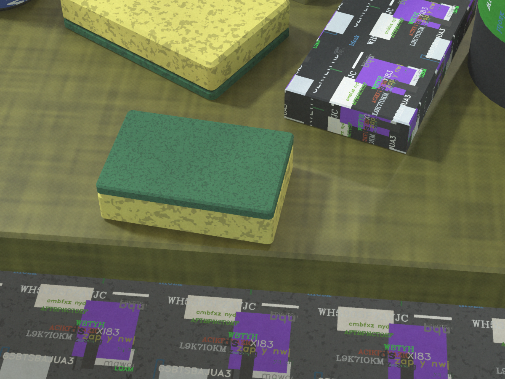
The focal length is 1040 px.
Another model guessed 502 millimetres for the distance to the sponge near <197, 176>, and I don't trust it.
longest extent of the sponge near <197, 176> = 88 millimetres.
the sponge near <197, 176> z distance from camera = 490 millimetres.
